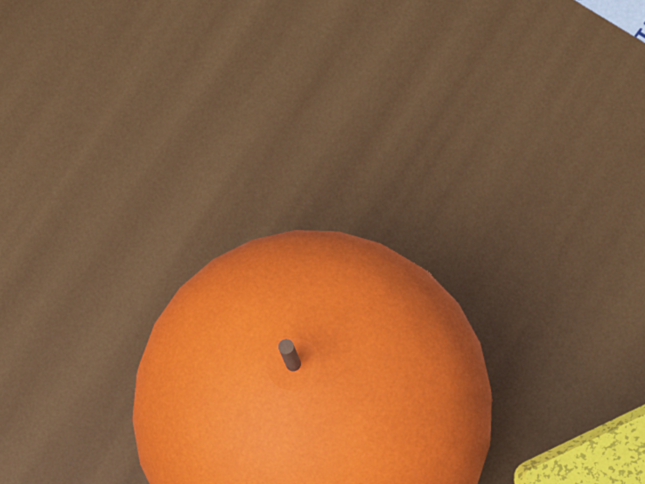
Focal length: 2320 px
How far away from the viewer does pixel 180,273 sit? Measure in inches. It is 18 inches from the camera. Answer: 18 inches
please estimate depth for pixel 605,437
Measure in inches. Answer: 15.7 inches
